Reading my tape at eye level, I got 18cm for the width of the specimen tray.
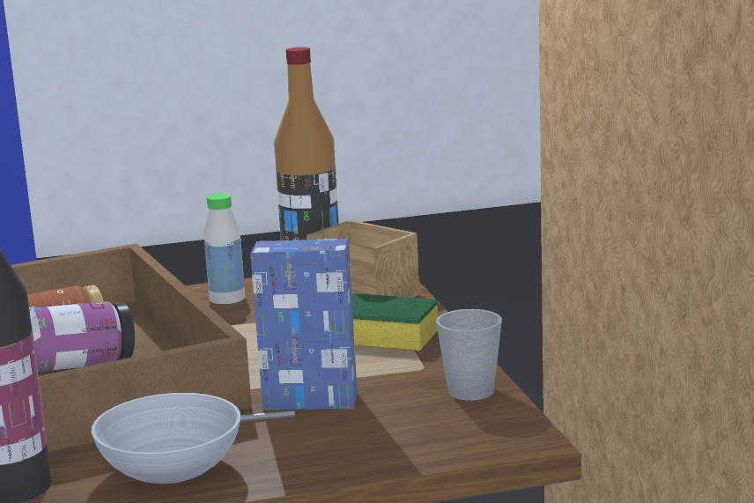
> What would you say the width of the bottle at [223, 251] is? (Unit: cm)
It measures about 4cm.
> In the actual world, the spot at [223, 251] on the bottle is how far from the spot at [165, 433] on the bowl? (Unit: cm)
Somewhere around 43cm.
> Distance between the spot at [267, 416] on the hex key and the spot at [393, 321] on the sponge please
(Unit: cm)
Roughly 22cm in a straight line.
